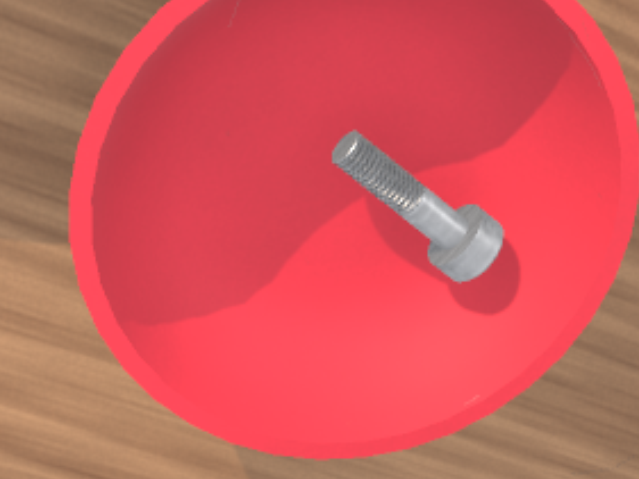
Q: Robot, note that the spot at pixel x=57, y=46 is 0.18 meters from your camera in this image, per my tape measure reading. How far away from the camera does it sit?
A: 0.18 meters.
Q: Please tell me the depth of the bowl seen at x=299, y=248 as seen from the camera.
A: 0.2 meters.
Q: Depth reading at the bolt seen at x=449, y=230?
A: 0.19 meters.
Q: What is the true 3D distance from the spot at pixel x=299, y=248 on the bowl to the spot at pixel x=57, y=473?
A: 0.06 meters.
